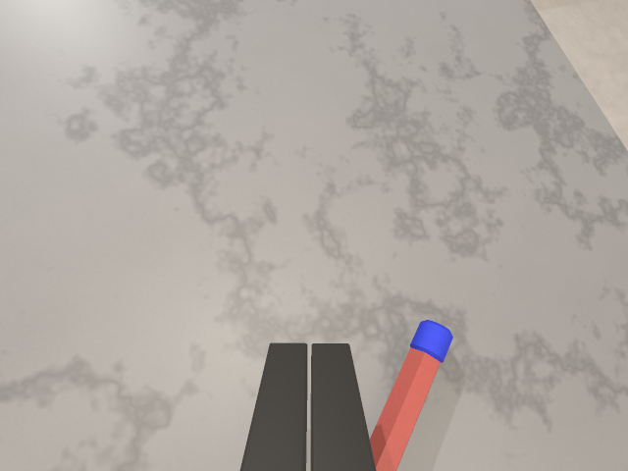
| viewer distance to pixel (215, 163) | 114 mm |
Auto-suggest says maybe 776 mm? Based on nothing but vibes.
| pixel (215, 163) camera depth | 114 mm |
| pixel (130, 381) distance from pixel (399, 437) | 70 mm |
